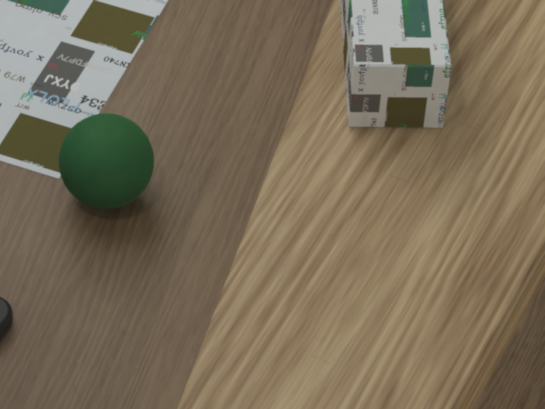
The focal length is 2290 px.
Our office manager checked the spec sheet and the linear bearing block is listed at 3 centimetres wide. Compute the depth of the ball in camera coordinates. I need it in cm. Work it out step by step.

Physical span ≈ 4.2 cm
Endpoints: (62, 178), (150, 143)
Span in pixels = √((150 - 62)² + (178 - 143)²) = 95 px
Distance = focal length × physical span / span in pixels = 2290 × 4.2 / 95 = 101.2 cm
